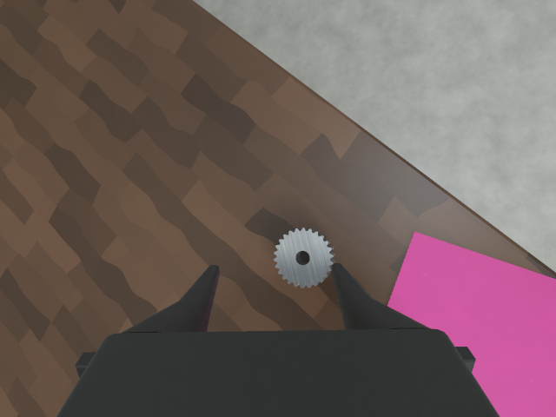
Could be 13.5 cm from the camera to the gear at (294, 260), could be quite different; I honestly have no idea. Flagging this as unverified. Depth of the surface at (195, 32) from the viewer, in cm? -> 23.8 cm
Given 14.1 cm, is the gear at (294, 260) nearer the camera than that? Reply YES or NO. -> NO
